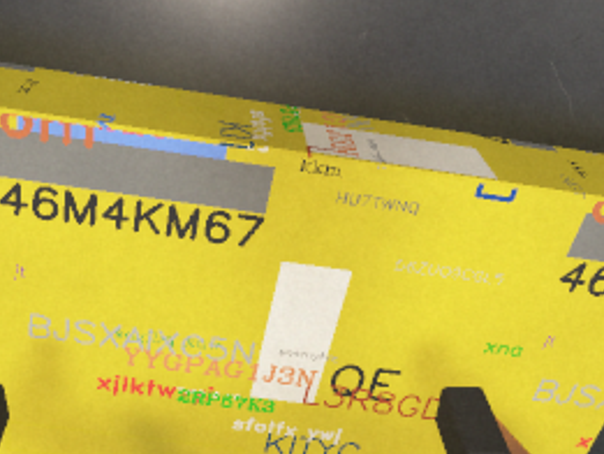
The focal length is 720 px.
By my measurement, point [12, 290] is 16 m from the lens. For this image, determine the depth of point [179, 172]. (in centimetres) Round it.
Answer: Around 15 centimeters
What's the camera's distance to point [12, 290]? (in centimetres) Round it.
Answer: It looks closer to 16 centimeters, so I'd double-check that 16 m.
